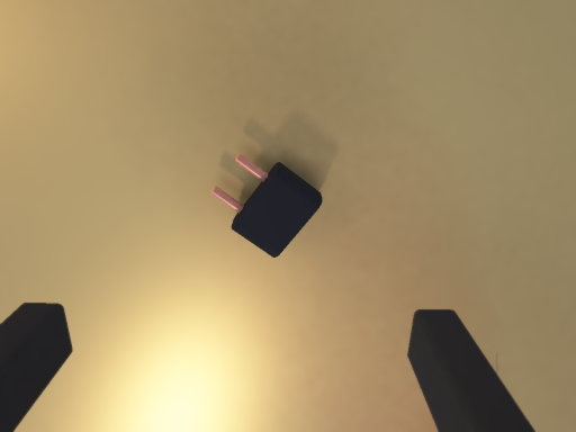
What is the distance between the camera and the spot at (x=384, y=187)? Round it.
8 inches
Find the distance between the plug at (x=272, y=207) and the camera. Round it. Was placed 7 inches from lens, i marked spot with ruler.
7 inches
